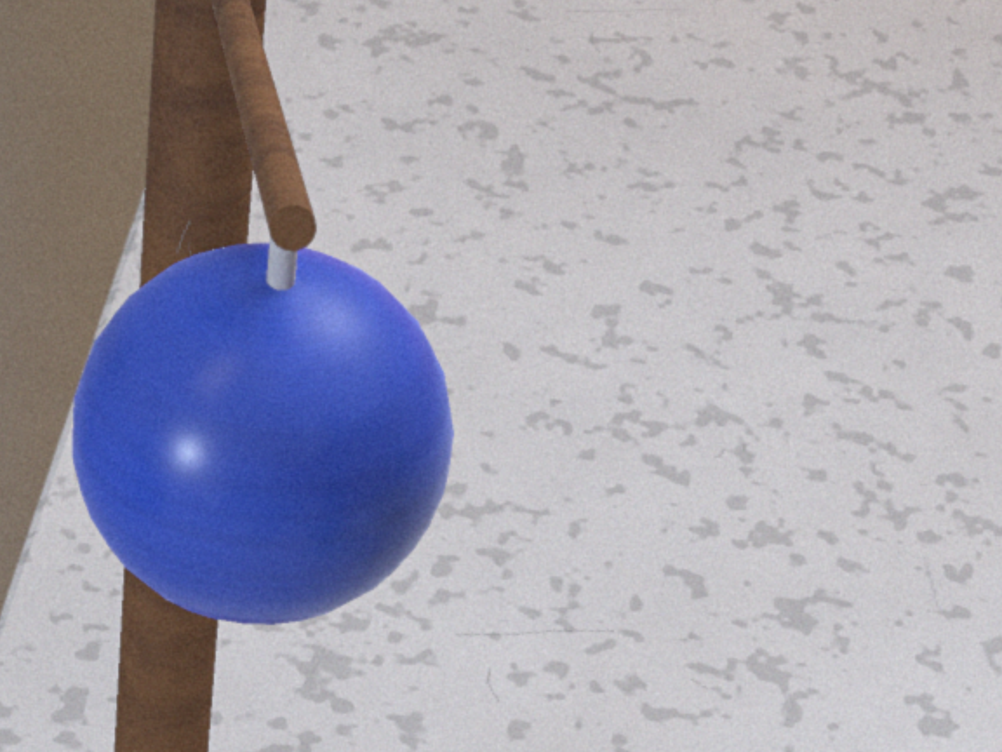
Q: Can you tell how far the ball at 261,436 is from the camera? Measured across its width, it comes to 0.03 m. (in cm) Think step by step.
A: Physical size ~ 3.0 cm (as stated)
Edge pixels: (73, 433), (453, 433)
Size in the image = 453 - 73 = 380 px
Focal length ~ 3510 px
Depth = focal length * physical size / size in the image = 3510 * 3.0 / 380 = 27.7 cm
